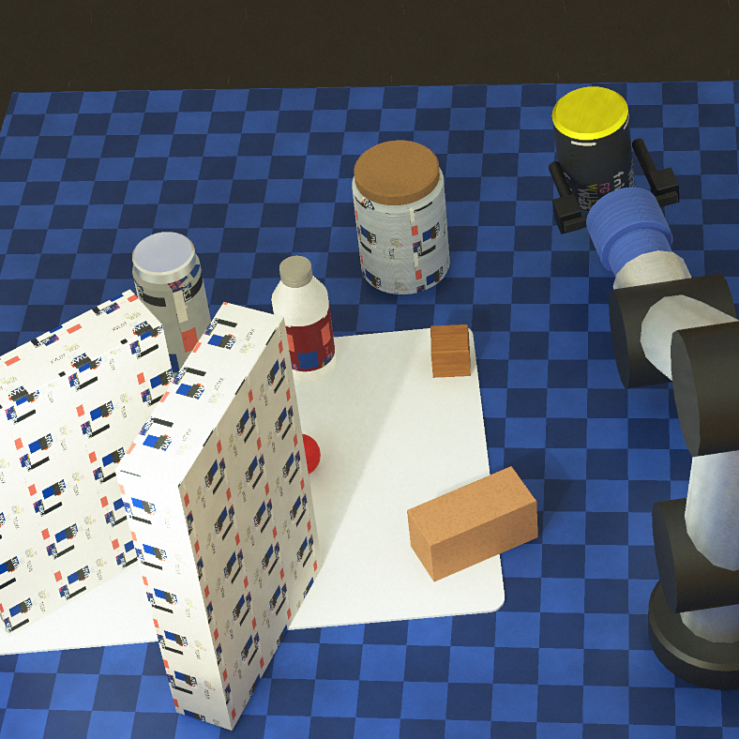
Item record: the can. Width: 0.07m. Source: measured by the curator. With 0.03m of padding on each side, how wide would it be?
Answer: It works out to 0.13m.
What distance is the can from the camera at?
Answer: 2.01m from the camera.
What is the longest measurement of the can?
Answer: It's 0.11m long.
